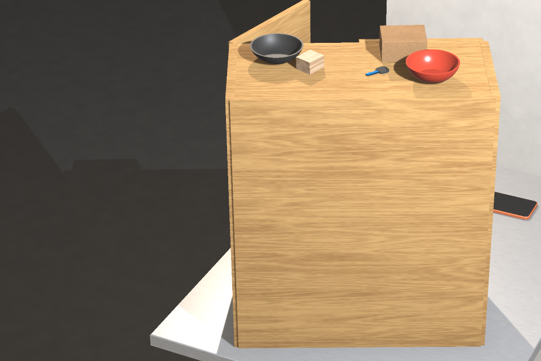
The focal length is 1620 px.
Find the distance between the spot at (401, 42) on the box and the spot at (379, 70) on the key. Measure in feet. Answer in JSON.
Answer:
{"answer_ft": 0.2}
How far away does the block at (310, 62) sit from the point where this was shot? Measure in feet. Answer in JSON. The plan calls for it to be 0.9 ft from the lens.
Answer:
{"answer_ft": 9.9}
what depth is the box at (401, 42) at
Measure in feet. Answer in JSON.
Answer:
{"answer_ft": 10}
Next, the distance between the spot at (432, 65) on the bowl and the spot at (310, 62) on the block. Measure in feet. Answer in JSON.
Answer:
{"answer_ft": 0.8}
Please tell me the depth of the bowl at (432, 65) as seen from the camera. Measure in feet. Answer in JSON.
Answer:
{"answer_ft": 10}
